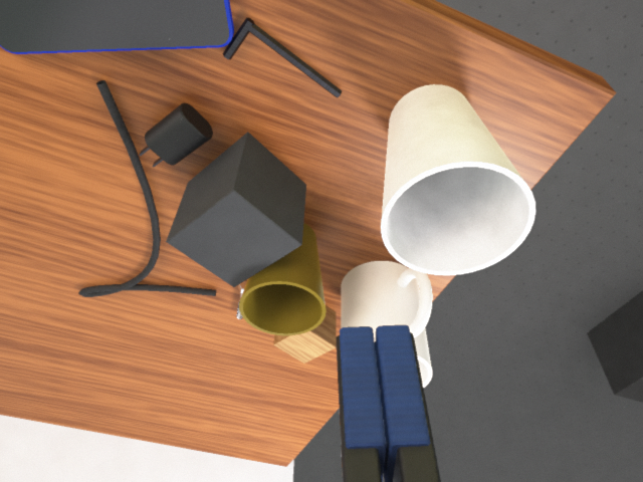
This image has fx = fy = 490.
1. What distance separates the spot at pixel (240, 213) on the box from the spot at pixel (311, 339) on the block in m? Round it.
0.19
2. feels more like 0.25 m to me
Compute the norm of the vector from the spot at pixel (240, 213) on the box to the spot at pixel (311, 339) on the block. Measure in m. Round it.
0.19
